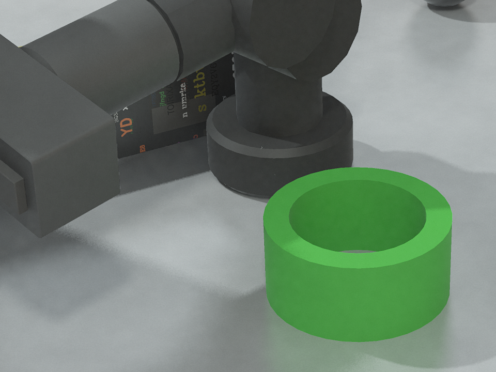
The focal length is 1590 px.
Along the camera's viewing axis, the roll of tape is 0.837 m out.
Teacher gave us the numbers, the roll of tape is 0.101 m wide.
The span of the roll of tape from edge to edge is 0.101 m.
